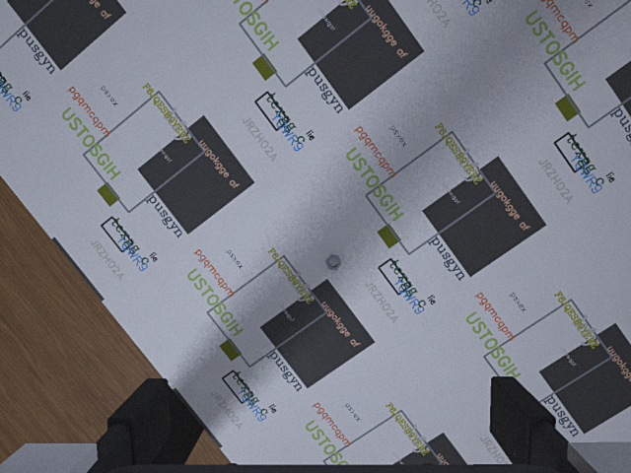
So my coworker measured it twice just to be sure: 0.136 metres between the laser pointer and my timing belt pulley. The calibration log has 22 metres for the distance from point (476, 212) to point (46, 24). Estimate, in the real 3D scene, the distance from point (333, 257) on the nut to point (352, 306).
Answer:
about 0.052 metres
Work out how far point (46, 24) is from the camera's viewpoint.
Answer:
about 0.378 metres
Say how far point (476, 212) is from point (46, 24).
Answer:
22 metres can't be right. It looks like about 0.425 metres.
